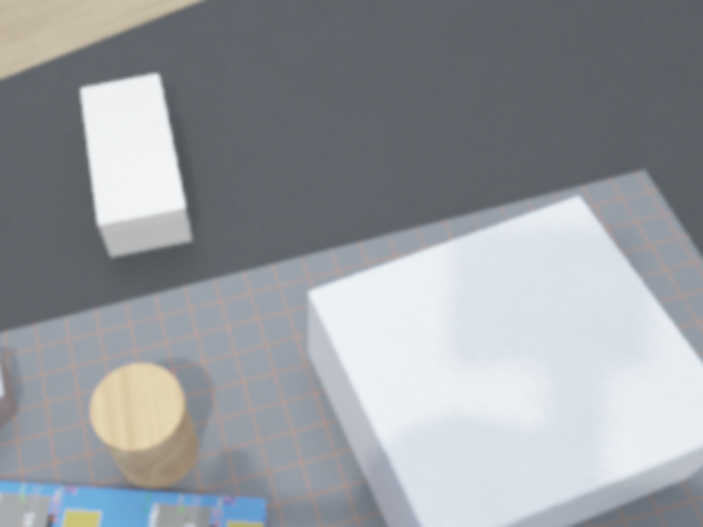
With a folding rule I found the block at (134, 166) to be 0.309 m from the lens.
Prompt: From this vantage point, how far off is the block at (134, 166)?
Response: You said it's 0.309 m.

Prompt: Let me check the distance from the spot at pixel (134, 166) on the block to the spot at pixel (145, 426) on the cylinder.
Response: 0.116 m

